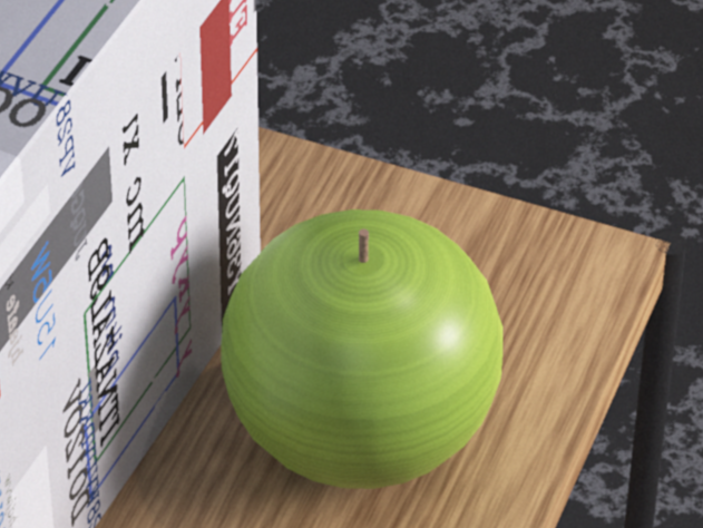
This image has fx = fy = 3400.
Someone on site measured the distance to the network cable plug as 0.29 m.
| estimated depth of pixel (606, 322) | 0.96 m |
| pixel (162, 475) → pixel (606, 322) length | 0.136 m |
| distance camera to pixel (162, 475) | 0.921 m |
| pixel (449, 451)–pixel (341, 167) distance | 0.135 m |
